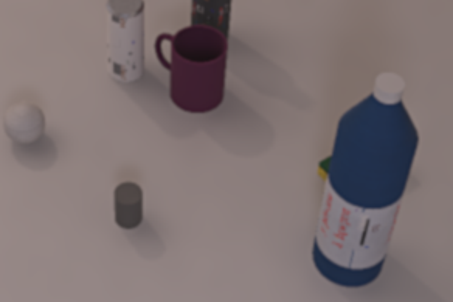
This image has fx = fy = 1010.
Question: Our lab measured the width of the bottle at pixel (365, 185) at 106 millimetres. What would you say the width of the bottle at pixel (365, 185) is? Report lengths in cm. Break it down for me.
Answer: True span: about 10.6 cm (given)
Answer: 10.6 cm
